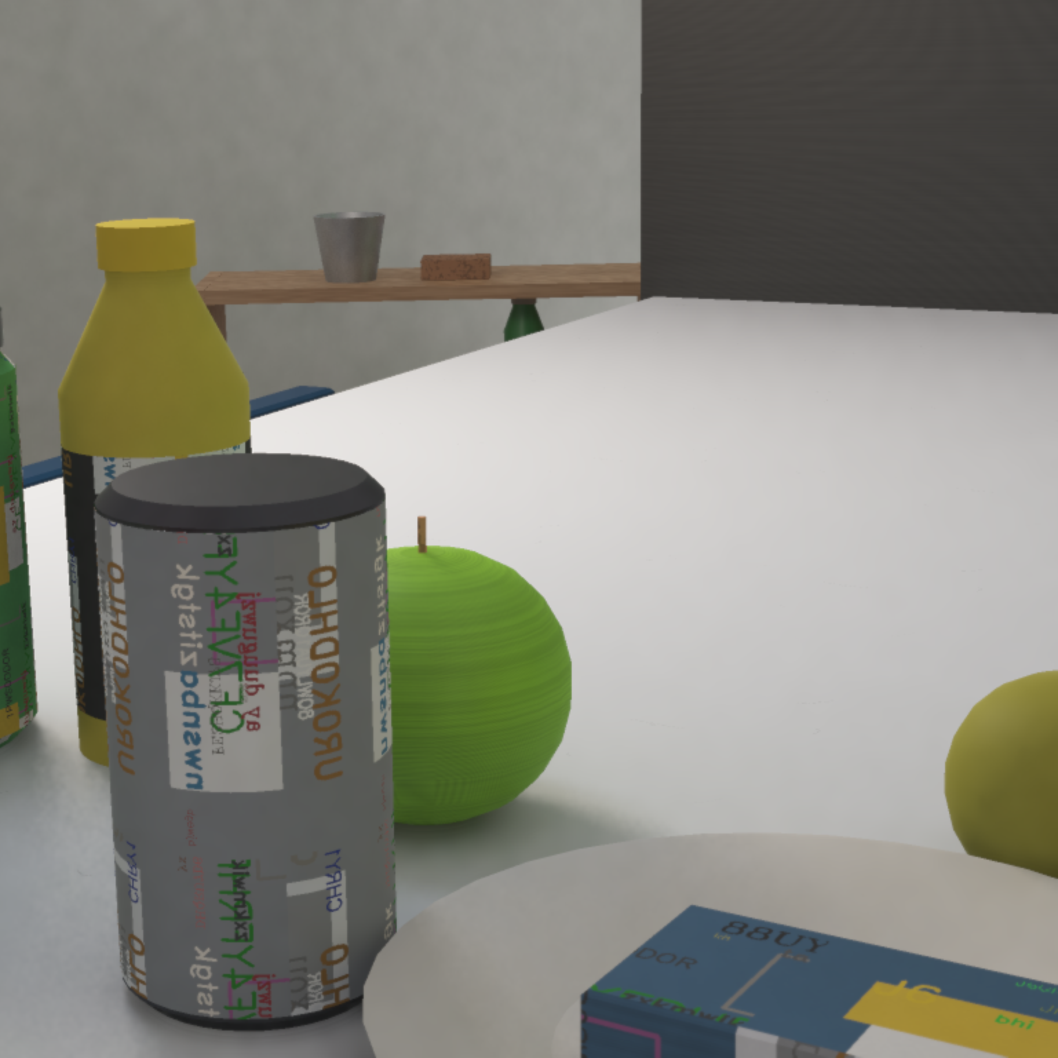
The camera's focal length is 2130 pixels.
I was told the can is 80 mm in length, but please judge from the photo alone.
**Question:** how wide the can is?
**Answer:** 64 mm

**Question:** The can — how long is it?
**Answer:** 132 mm

